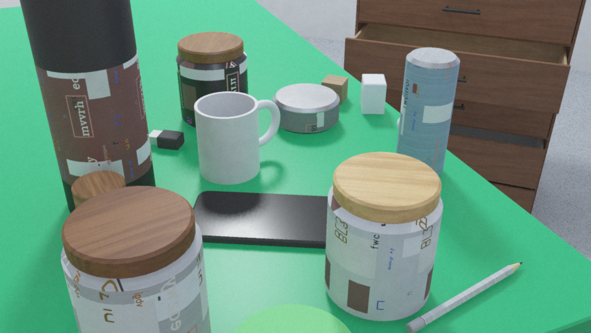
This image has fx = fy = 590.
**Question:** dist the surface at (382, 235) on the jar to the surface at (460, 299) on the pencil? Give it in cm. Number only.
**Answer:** 11.1

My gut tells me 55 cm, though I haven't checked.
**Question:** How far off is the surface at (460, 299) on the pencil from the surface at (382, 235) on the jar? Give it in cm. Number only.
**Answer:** 11.1

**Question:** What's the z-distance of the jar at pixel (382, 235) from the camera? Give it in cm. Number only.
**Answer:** 41.3

